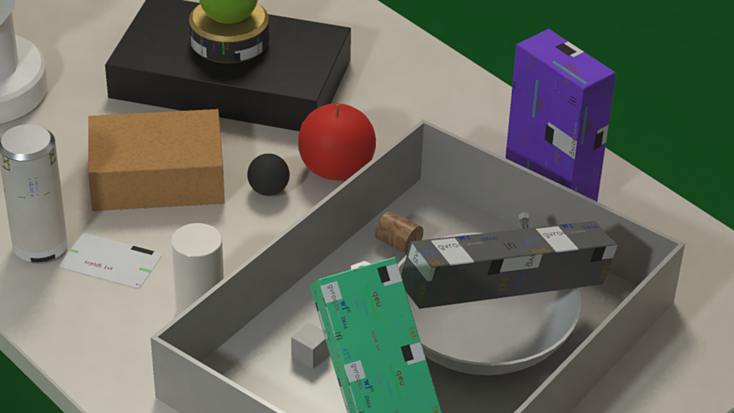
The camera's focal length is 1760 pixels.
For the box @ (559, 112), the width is 0.1 metres.
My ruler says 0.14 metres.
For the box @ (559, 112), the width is 0.14 metres.
